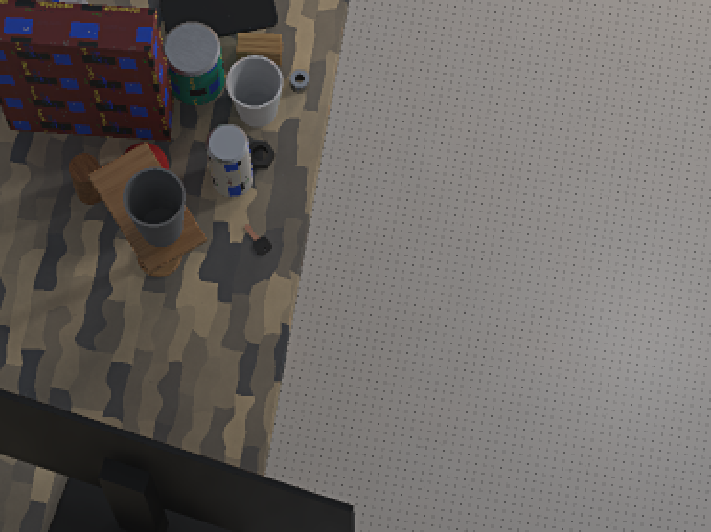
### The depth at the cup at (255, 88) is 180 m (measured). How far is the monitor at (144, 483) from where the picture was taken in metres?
2.93 m from the camera.

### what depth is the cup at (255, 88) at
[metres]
It looks closer to 3.36 m, so I'd double-check that 180 m.

